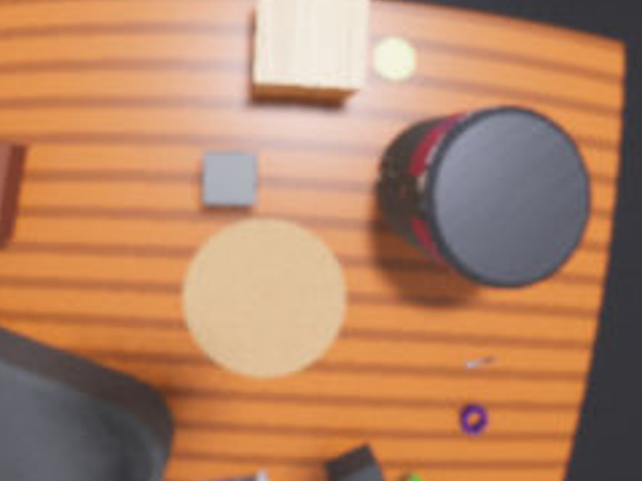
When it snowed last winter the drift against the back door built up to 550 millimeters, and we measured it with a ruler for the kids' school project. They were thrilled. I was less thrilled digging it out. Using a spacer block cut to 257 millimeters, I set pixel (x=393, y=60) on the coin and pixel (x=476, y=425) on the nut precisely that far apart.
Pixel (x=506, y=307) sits 427 millimeters from the camera.
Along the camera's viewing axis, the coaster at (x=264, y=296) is 406 millimeters out.
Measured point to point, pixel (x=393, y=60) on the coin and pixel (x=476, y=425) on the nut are 257 millimeters apart.
